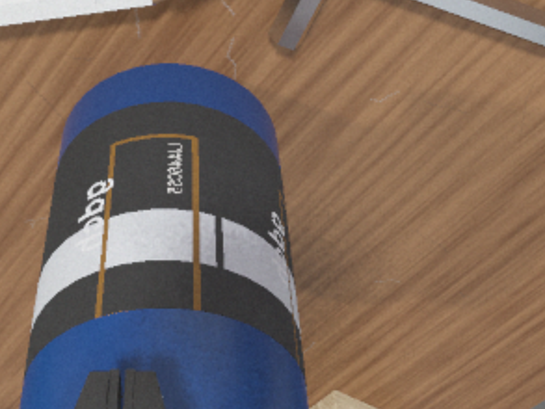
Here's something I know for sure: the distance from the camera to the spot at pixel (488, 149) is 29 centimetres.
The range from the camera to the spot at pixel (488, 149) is 29 centimetres.
